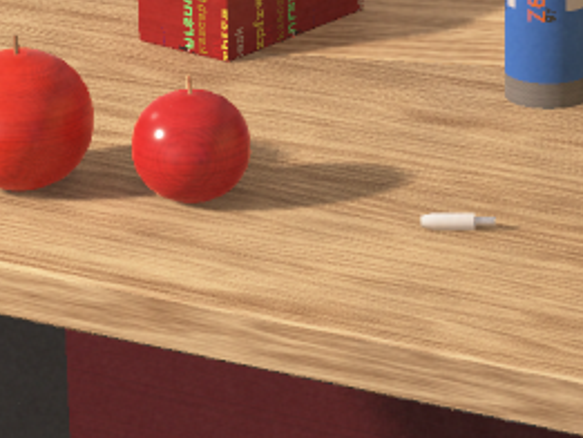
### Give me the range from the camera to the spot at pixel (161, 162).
about 180 cm

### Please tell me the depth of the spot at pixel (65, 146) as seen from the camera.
about 182 cm

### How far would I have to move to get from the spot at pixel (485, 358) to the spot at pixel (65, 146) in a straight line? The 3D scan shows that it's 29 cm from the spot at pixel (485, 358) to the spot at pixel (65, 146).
29 cm

